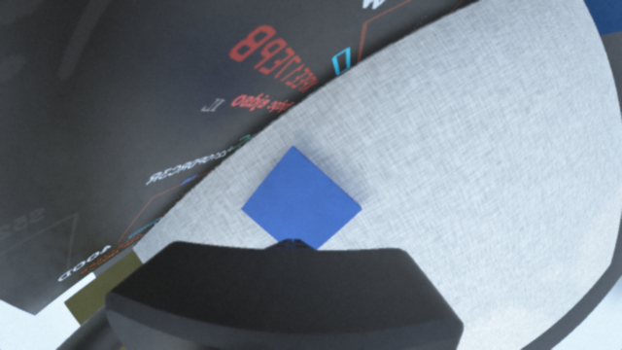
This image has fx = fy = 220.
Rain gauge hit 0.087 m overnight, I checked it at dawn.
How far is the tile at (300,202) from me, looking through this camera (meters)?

roughly 0.21 metres

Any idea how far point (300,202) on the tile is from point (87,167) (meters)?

roughly 0.176 metres

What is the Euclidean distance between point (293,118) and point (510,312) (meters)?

roughly 0.454 metres

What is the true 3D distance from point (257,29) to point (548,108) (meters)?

roughly 0.306 metres

